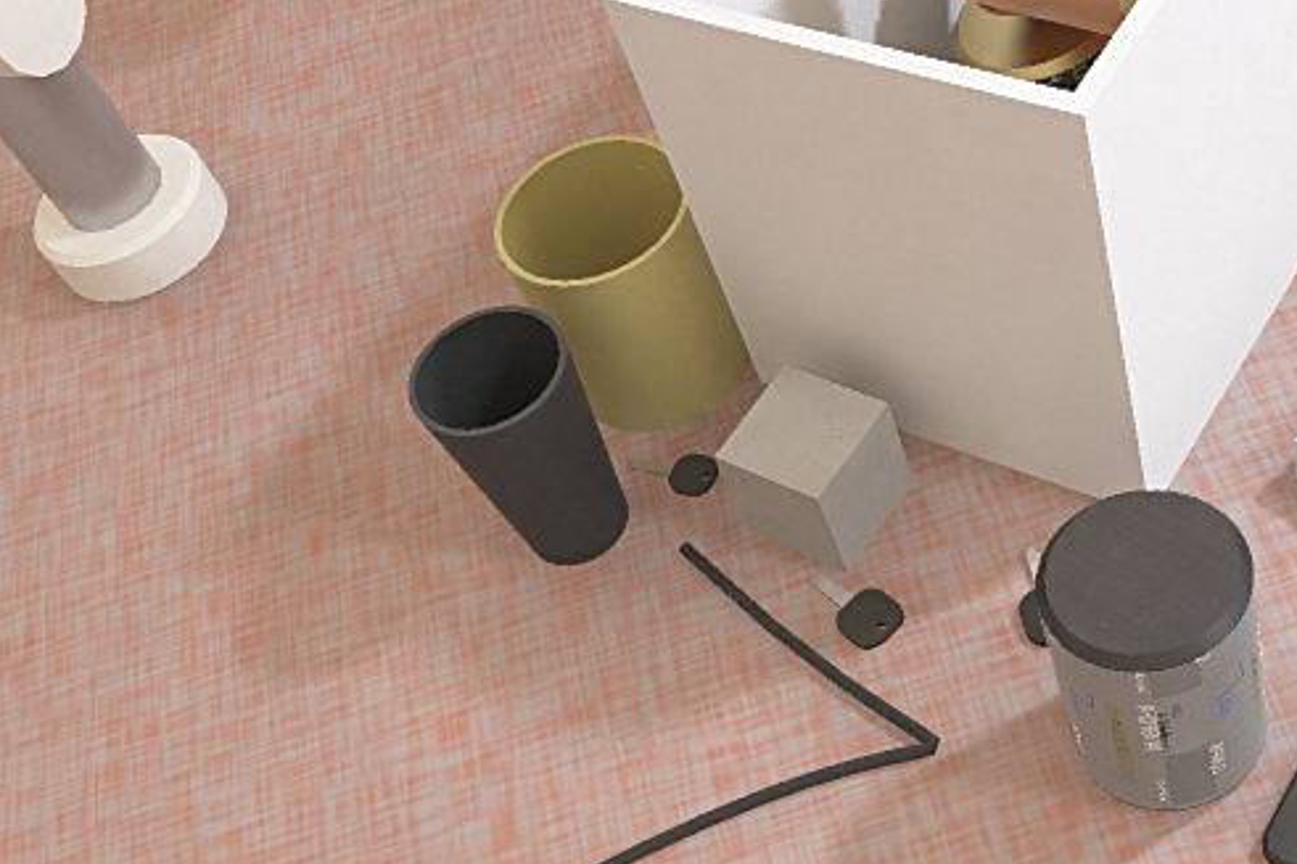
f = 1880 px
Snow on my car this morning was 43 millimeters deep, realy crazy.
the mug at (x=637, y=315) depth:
801 millimeters
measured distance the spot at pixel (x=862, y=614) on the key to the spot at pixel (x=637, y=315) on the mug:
161 millimeters
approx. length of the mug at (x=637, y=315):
130 millimeters
